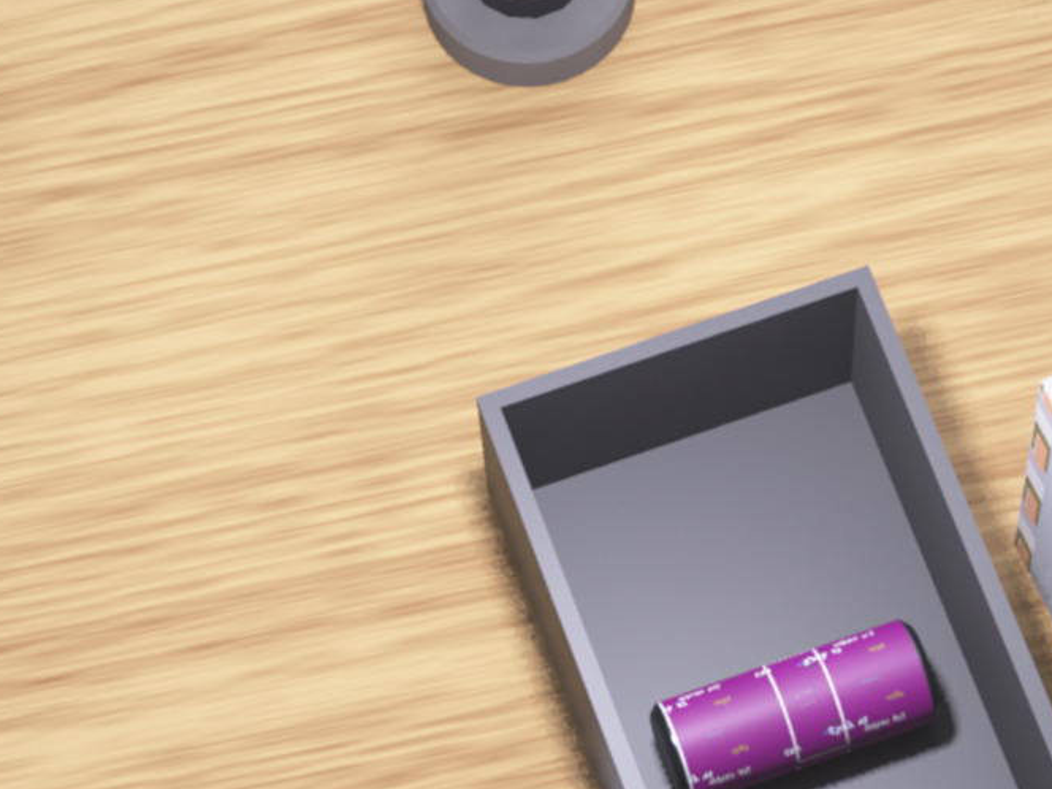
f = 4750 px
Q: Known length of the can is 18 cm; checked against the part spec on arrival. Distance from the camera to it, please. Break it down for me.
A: Real size = 18.0 cm, as given
Edge pixels: (660, 759), (929, 665)
Size in the image = √((929 - 660)² + (759 - 665)²) = 285 px
Depth = focal length · real size / size in the image = 4750 · 18.0 / 285 = 300.0 cm
